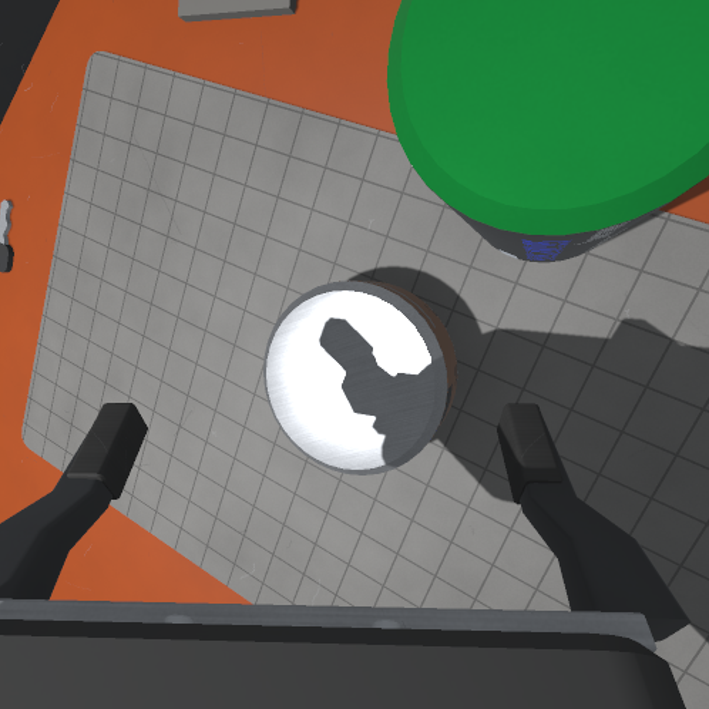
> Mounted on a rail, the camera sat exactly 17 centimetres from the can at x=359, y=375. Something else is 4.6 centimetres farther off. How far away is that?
Going by the figure you gave, it's 21.6 centimetres.
